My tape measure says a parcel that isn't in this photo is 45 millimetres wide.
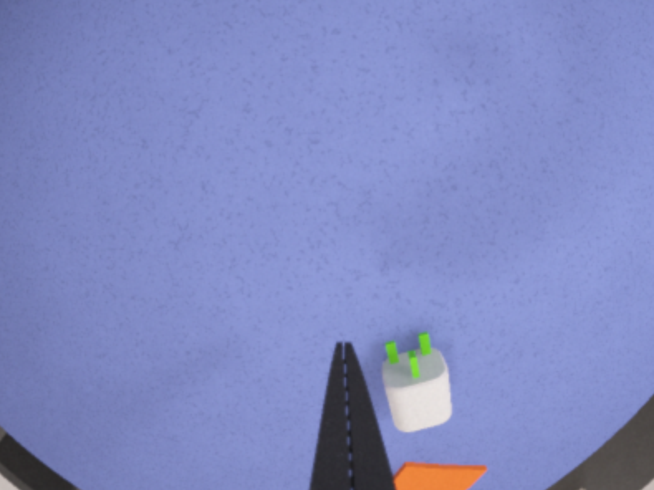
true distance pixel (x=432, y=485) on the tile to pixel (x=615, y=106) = 370 millimetres
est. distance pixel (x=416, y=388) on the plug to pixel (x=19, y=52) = 376 millimetres
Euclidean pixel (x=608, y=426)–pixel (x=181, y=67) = 541 millimetres
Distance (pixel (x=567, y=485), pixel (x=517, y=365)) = 2381 millimetres
